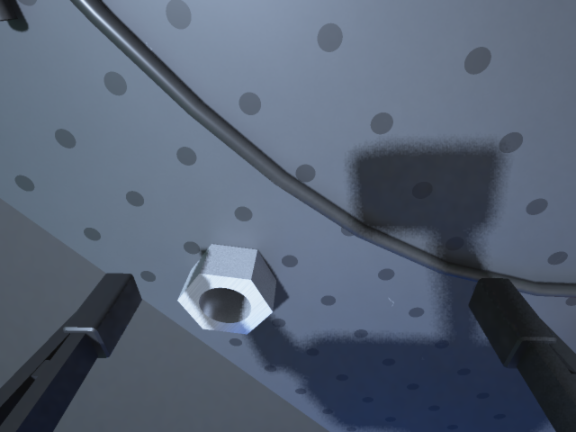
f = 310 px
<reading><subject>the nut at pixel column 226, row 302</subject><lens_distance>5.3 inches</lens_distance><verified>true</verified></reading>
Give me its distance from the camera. 5.3 inches
